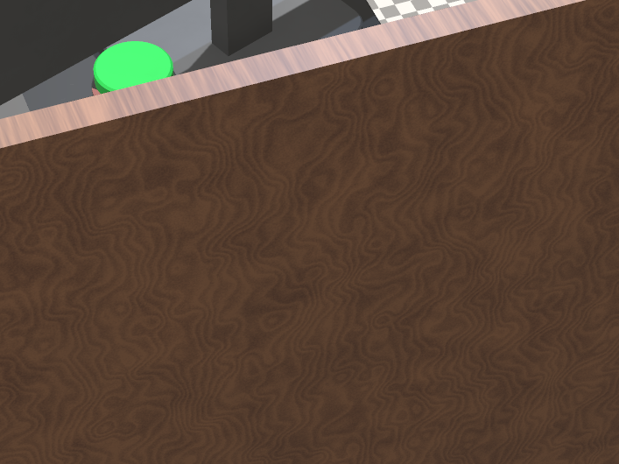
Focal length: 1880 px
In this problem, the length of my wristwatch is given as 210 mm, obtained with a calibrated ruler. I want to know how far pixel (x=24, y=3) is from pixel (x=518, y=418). 591 mm or so.
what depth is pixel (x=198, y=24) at The depth is 1814 mm.
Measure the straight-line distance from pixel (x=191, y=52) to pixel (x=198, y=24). I get 41 mm.
